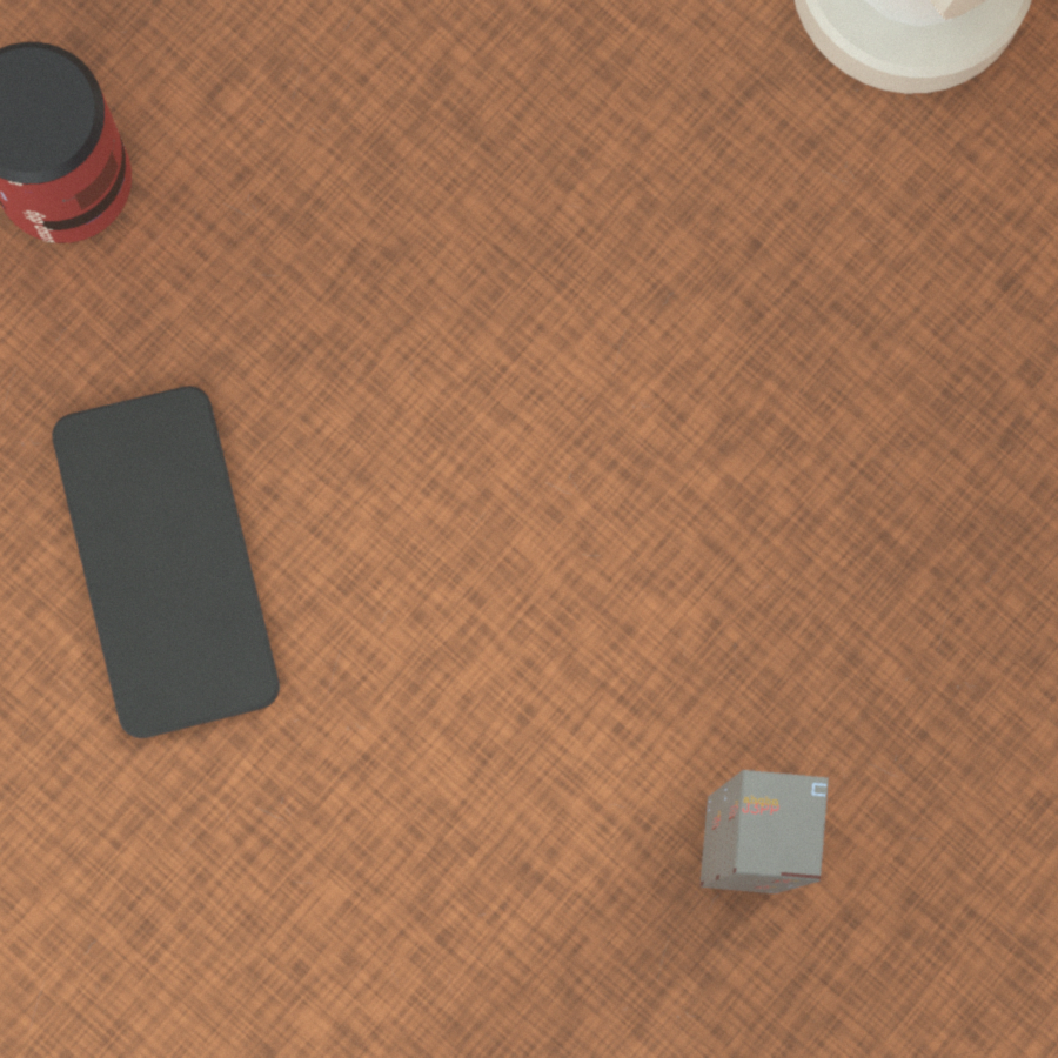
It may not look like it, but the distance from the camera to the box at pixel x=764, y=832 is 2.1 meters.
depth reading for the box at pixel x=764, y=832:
2.1 meters
